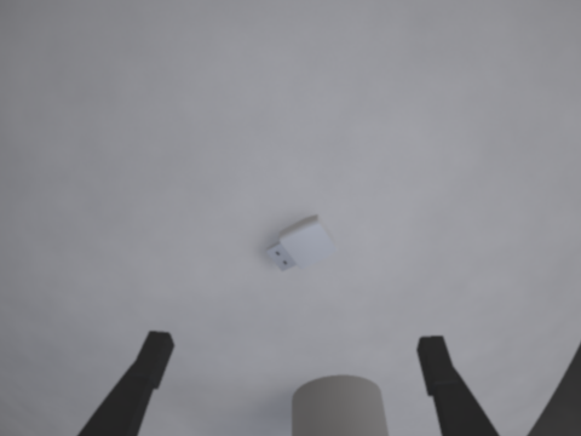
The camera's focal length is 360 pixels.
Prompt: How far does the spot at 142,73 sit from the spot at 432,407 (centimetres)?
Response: 29.8 cm

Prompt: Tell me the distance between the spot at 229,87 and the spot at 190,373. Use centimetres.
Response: 18.8 cm

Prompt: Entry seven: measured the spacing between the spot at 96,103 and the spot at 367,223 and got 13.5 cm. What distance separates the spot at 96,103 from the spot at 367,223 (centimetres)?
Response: 13.5 cm

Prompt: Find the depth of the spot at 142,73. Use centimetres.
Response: 13.3 cm

